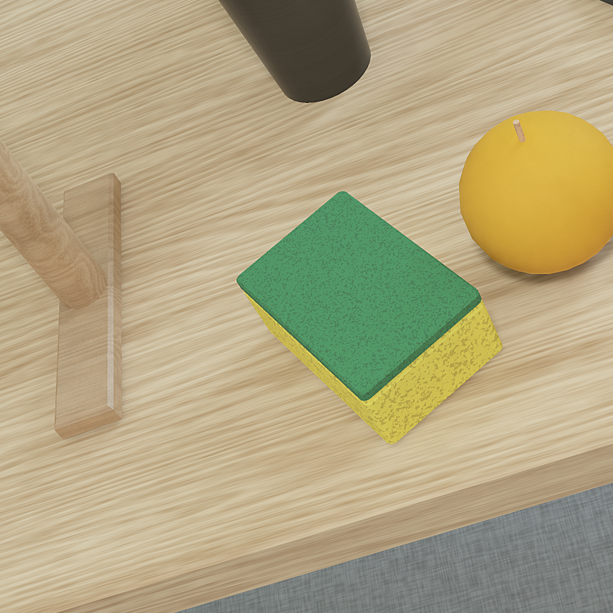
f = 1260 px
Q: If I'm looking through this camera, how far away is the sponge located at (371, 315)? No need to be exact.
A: The sponge located at (371, 315) sits about 50 centimetres away.
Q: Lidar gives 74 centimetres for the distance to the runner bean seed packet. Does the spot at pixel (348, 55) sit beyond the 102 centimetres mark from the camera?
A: No
